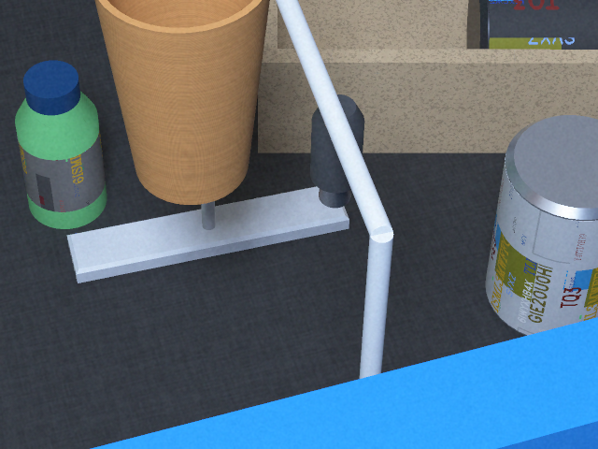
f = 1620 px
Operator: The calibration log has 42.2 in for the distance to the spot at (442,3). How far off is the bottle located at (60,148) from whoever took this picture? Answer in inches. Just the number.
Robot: 35.1
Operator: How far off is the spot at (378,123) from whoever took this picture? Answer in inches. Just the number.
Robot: 38.1
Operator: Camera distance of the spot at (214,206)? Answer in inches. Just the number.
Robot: 36
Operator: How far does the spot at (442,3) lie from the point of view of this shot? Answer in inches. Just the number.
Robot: 42.2
